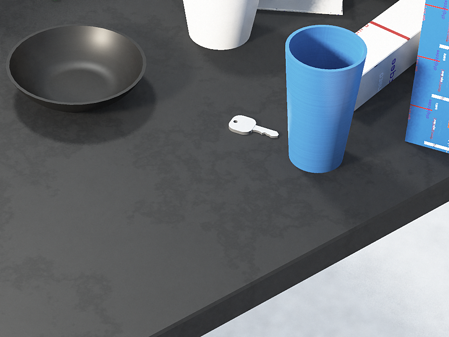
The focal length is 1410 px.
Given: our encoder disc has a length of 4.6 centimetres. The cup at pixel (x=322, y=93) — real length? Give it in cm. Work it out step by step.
Depth ≈ 118.2 cm
Endpoints: (326, 25), (326, 172)
Size in pixels = 172 − 25 = 147 px
Actual size = depth × size in pixels / focal length = 118.2 × 147 / 1410 = 12.3 cm
